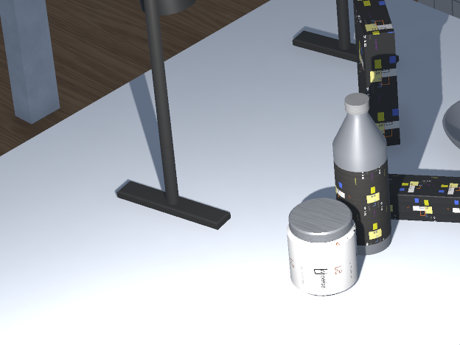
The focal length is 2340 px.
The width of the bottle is 0.2 feet.
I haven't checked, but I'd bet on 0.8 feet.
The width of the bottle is 0.2 feet.
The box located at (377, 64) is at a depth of 10.1 feet.
